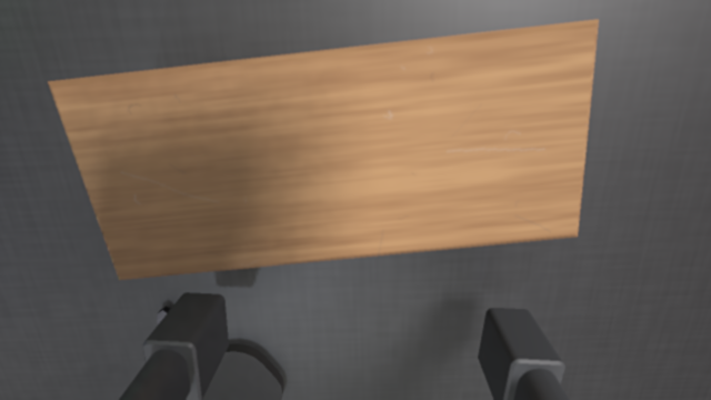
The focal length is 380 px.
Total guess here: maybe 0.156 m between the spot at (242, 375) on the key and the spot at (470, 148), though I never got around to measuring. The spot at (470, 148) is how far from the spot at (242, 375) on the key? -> 0.096 m
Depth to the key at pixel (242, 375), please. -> 0.115 m
